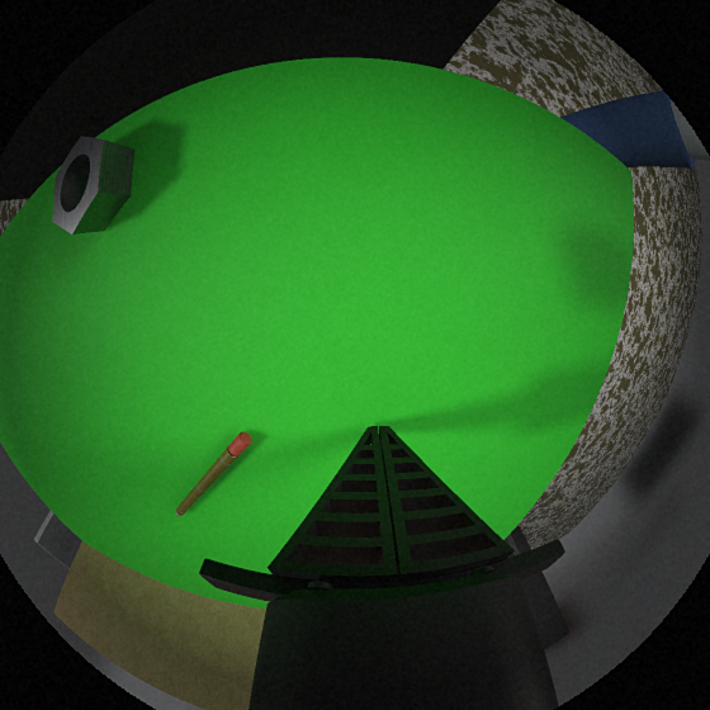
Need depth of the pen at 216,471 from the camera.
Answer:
11.2 cm
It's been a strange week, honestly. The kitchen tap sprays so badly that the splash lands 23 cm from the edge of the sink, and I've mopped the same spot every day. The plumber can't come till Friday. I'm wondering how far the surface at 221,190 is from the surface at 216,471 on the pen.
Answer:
13.1 cm
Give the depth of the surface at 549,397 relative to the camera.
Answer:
11.9 cm
